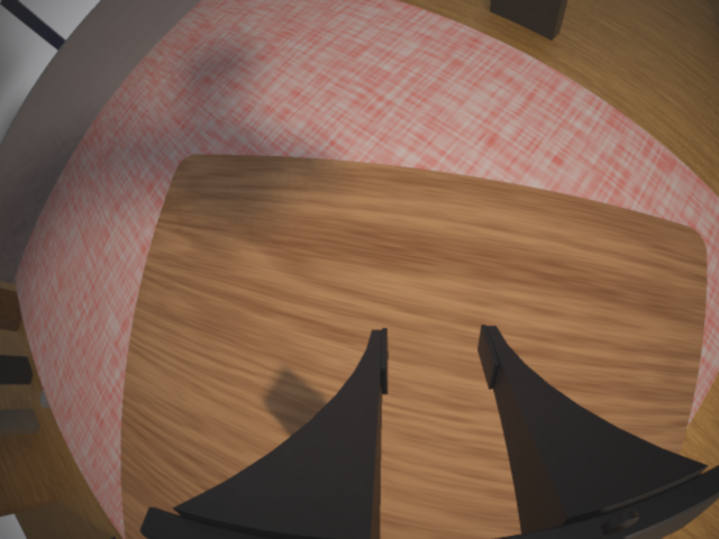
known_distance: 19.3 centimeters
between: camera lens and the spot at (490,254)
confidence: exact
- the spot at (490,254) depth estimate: 19.3 centimeters
